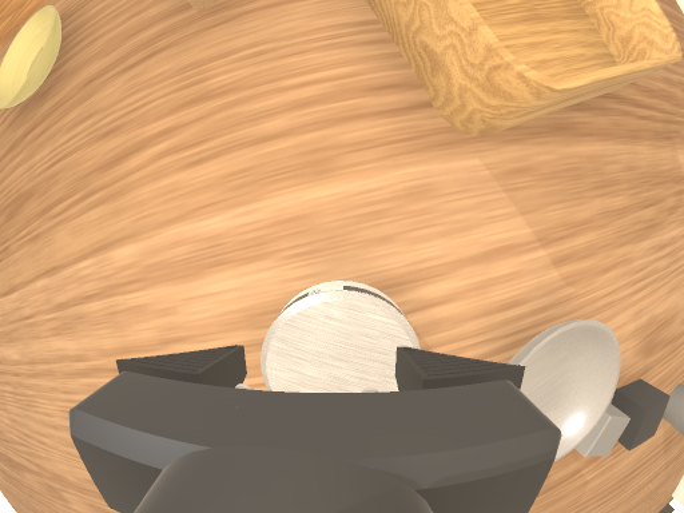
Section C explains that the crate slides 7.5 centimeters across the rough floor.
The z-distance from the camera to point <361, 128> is 16.7 centimeters.
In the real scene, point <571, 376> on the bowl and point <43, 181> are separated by 47.6 centimeters, point to point.
